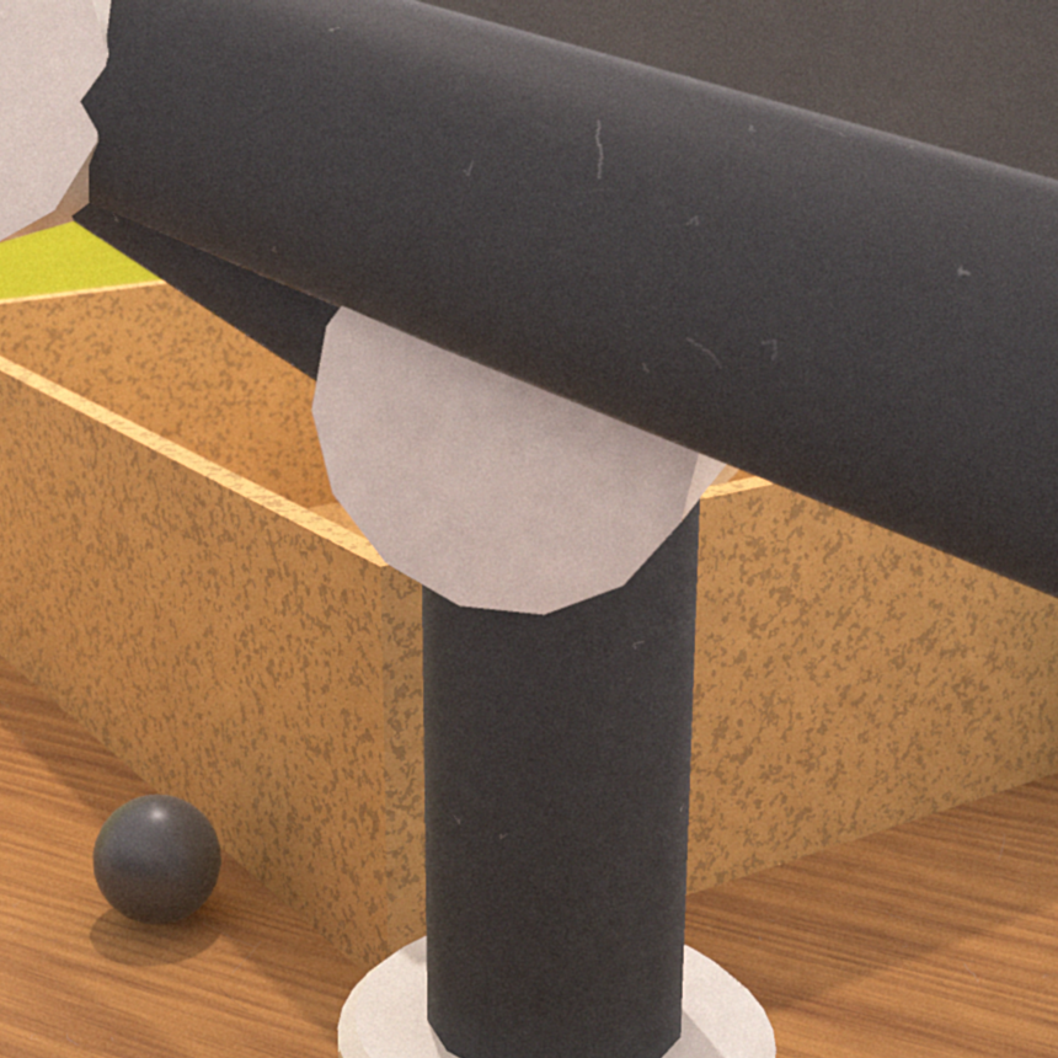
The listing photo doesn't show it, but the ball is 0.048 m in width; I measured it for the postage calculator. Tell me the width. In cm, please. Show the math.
Physical size ≈ 4.8 cm (your figure)
There's nothing to calculate: the width is 4.8 cm.
